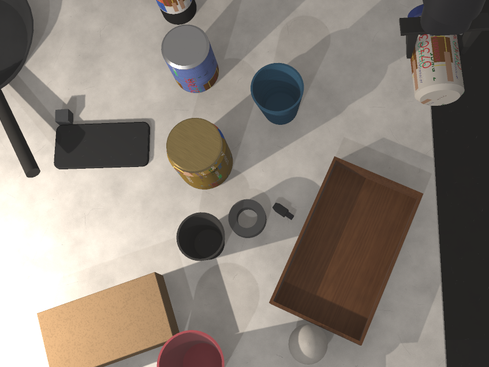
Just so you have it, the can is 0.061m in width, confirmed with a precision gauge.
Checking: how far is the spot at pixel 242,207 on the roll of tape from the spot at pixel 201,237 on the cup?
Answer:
around 0.069m
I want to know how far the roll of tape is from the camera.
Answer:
around 0.92m
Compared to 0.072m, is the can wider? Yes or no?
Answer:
no
